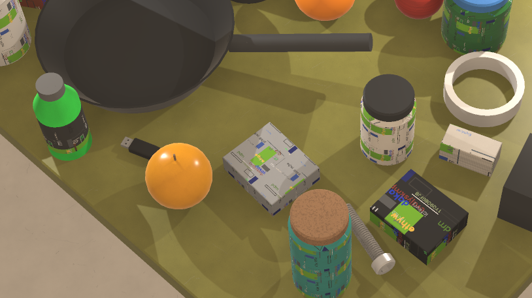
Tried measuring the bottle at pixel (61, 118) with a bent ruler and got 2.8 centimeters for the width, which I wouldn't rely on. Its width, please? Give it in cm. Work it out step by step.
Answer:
Depth ≈ 133.1 cm
Endpoints: (39, 124), (82, 108)
Size in the image = √((82 - 39)² + (124 - 108)²) = 46 px
Focal length ≈ 1200 px
True size = depth × size in the image / focal length = 133.1 × 46 / 1200 = 5.1 cm
